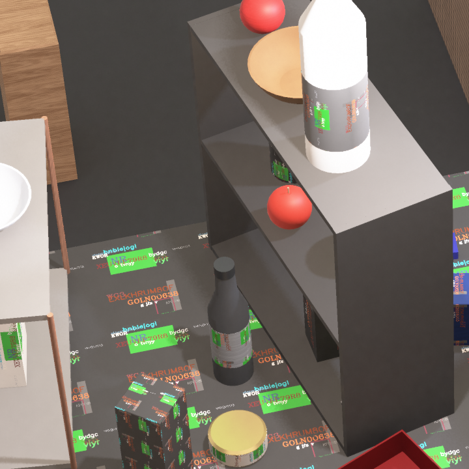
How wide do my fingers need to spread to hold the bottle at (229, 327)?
0.06 metres

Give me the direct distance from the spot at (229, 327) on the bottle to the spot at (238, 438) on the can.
0.16 metres

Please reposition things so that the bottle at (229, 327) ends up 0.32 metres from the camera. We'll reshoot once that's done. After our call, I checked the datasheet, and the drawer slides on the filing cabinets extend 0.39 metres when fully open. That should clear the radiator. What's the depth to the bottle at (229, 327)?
4.14 metres

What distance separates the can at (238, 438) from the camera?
4.12 metres

